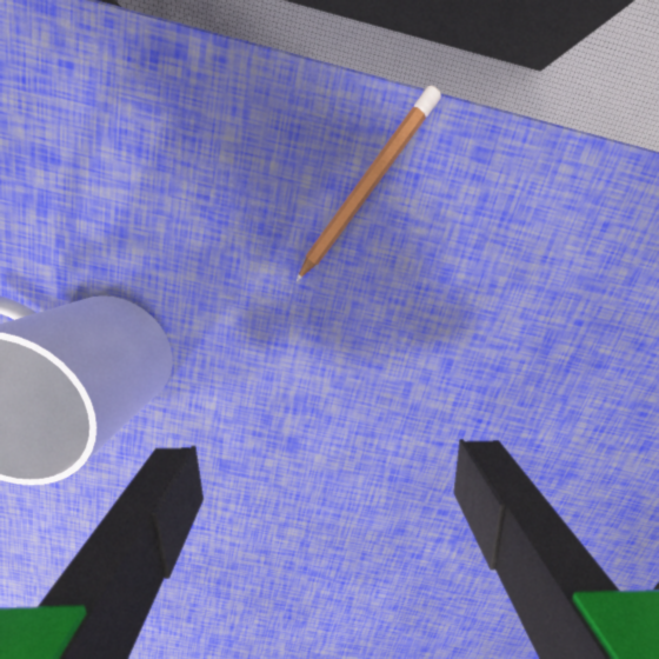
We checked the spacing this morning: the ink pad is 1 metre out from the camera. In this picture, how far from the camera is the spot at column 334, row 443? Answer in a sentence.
The z-distance from the camera to the spot at column 334, row 443 is 0.262 metres.
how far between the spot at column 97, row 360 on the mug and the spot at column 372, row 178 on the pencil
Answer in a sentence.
The direct distance between the spot at column 97, row 360 on the mug and the spot at column 372, row 178 on the pencil works out to 0.177 metres.
